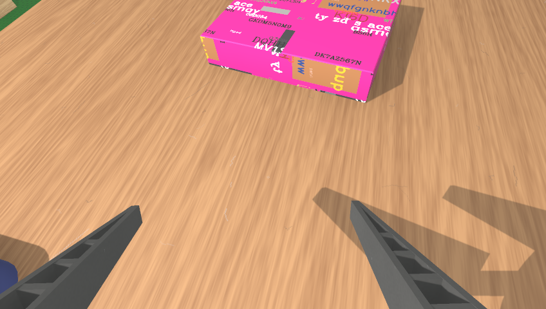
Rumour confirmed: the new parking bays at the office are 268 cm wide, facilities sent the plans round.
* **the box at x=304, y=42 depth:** 23.5 cm
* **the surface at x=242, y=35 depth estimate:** 24.8 cm
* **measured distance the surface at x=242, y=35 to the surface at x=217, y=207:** 15.4 cm
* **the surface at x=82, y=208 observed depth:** 20 cm
